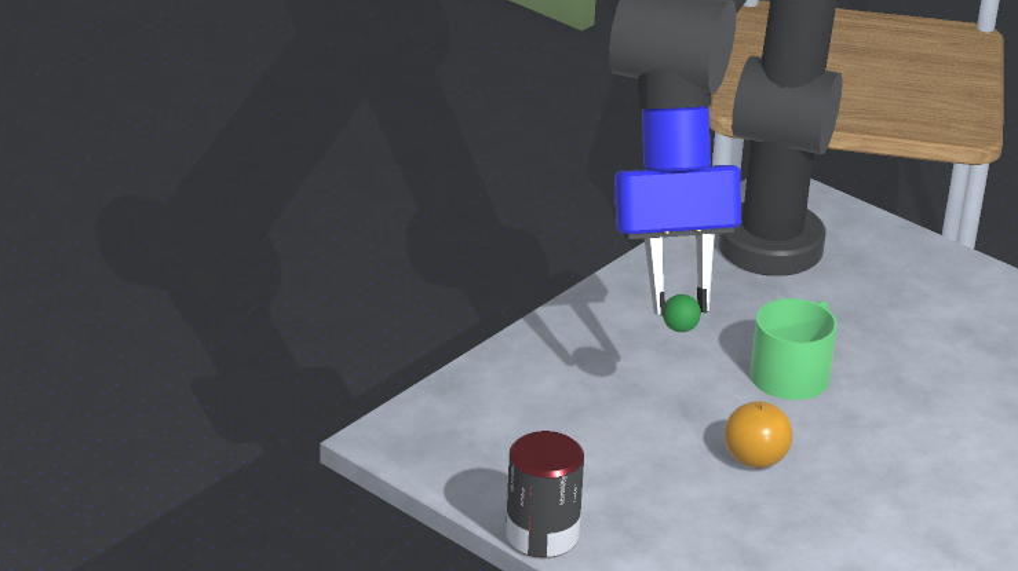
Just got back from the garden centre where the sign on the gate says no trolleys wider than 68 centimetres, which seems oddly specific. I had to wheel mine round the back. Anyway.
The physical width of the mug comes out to 9 centimetres.
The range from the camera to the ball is 238 centimetres.
